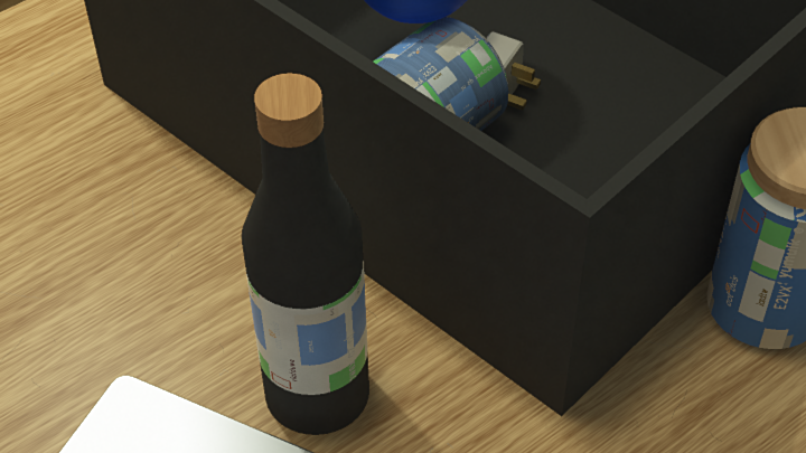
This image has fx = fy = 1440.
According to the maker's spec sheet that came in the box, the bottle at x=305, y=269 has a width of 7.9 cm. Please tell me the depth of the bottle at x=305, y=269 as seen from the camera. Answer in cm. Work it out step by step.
True size ≈ 7.9 cm (given)
Endpoints: (245, 260), (361, 247)
Size in pixels = √((361 − 245)² + (260 − 247)²) = 117 px
Distance from the camera = focal length × true size ÷ size in pixels = 1440 × 7.9 ÷ 117 = 97.2 cm
